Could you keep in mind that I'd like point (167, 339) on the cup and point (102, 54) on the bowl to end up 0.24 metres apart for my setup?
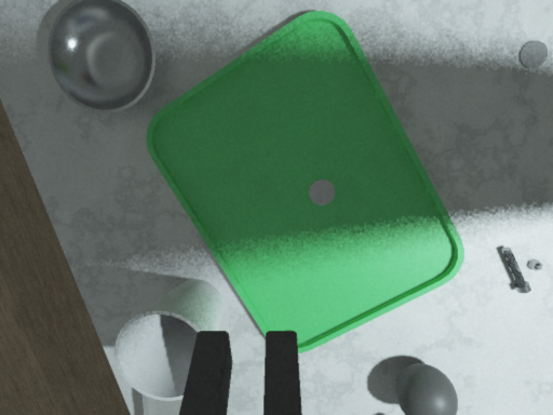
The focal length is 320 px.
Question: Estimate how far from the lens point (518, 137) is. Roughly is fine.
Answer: ~0.3 metres

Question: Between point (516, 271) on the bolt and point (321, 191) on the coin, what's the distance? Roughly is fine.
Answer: ~0.21 metres

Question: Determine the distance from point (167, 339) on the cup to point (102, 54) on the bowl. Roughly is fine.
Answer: ~0.29 metres

